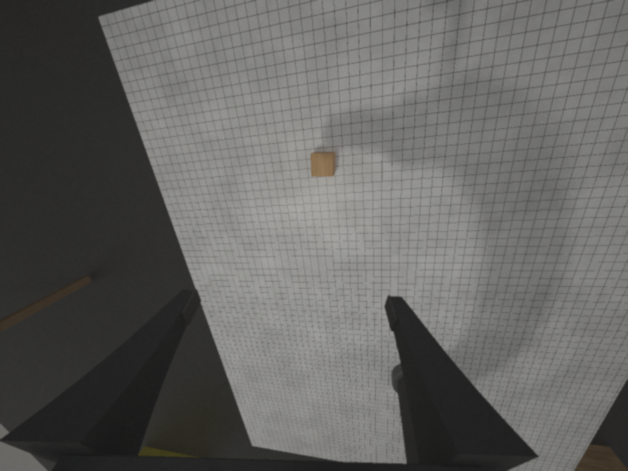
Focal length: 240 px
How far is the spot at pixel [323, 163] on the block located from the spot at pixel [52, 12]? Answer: Approx. 57.6 inches
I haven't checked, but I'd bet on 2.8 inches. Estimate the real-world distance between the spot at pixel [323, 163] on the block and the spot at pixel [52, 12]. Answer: Approx. 57.6 inches
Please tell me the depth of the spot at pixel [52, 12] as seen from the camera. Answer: Approx. 37 inches
